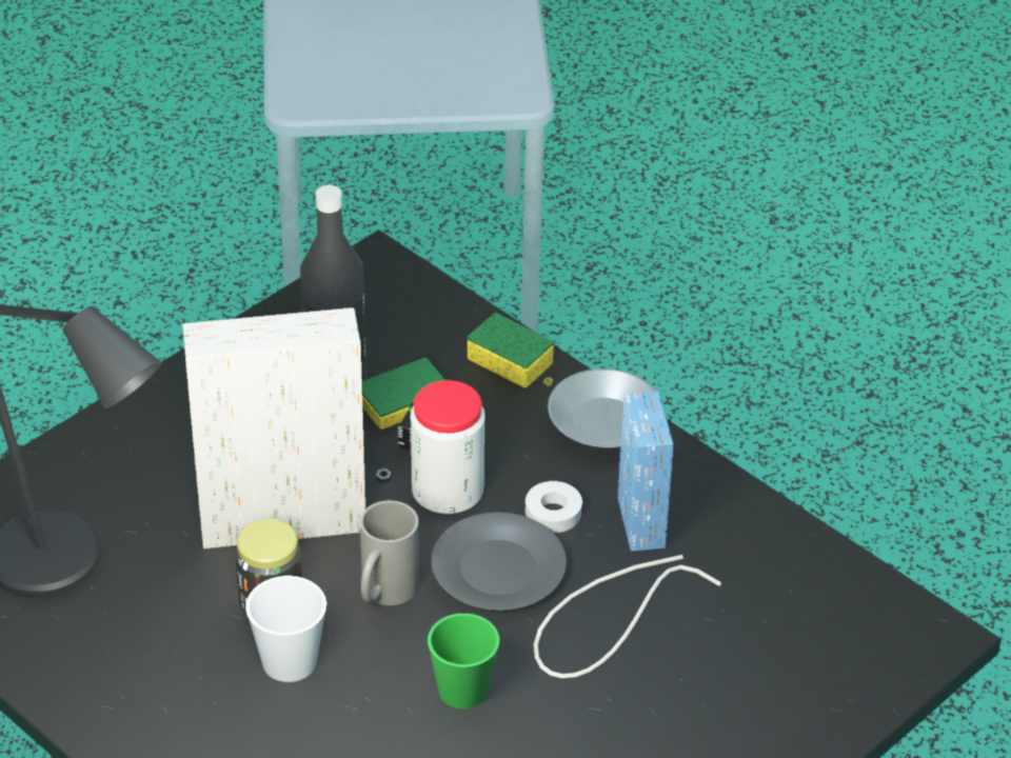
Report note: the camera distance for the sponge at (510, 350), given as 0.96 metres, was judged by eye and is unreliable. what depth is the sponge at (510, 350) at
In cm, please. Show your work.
Real size ≈ 6.9 cm
Edge pixels: (498, 373), (522, 325)
Size in the image = √((522 - 498)² + (373 - 325)²) = 54 px
Focal length ≈ 2620 px
Distance from the camera = focal length · real size / size in the image = 2620 · 6.9 / 54 = 334.8 cm
